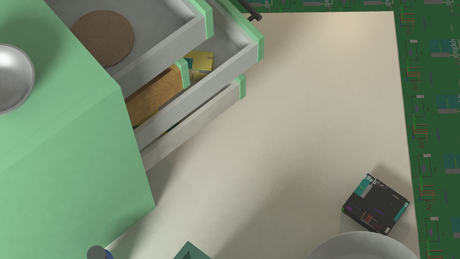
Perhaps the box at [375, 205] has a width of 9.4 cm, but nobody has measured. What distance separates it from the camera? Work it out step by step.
Real span ≈ 8.9 cm
Endpoints: (354, 191), (397, 221)
Span in pixels = sqrt((397 - 354)^2 + (221 - 191)^2) = 52 px
Focal length ≈ 820 px
Distance = focal length * real span / span in pixels = 820 * 8.9 / 52 = 140.3 cm
